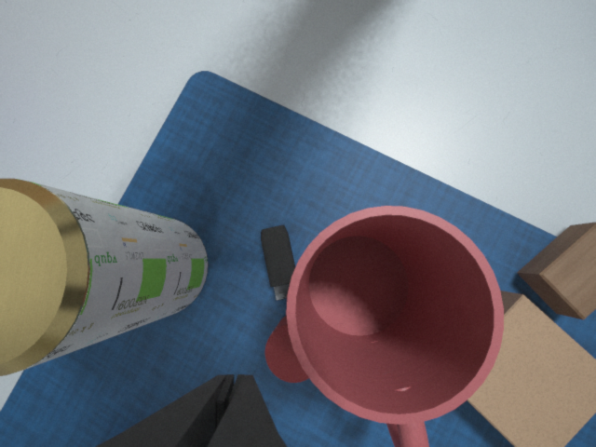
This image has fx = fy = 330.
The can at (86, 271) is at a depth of 4.2 inches.
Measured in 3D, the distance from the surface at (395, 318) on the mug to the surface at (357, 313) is 0.9 inches.
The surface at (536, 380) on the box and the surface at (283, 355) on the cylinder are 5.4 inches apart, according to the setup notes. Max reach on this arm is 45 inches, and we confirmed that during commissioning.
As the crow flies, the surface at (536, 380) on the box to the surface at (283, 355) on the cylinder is 5.4 inches.
